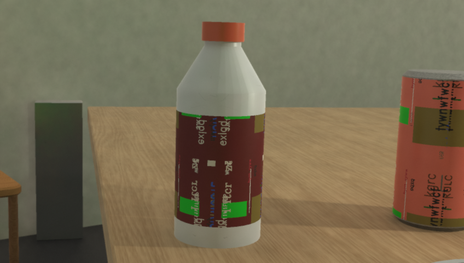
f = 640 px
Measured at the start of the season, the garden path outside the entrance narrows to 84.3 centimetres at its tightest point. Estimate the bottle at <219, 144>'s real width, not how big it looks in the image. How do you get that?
Distance ≈ 44.7 cm
Endpoints: (175, 134), (263, 136)
Size in the image = sqrt((263 - 175)^2 + (136 - 134)^2) = 88 px
True size = distance * size in the image / focal length = 44.7 * 88 / 640 = 6.1 cm
